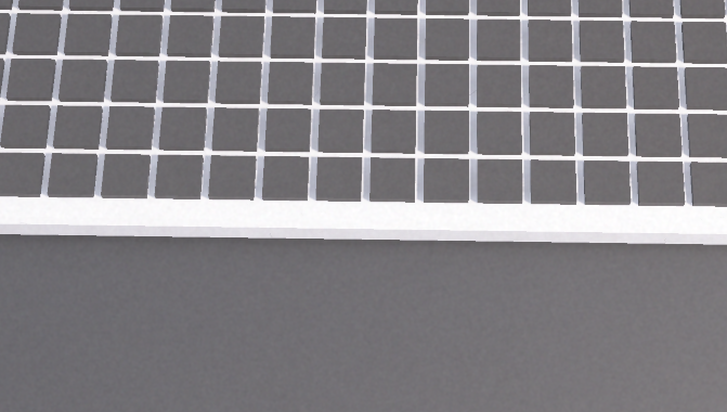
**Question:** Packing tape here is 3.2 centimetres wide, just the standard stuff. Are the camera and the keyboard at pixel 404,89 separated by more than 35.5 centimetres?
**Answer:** yes

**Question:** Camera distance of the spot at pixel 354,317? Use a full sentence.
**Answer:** The distance between the lens and the spot at pixel 354,317 is 55.2 centimetres.

